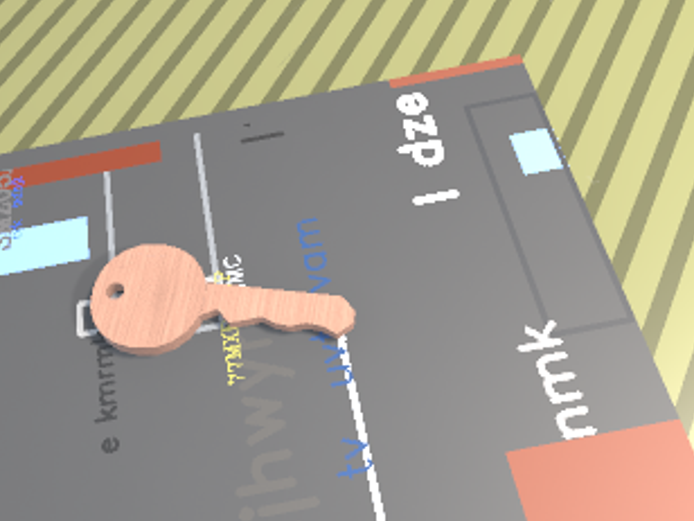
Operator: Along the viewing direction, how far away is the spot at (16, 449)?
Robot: 16.9 cm.
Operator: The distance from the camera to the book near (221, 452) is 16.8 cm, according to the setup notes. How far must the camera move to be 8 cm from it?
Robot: 8.8 cm.
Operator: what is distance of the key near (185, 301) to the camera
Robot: 18 cm.
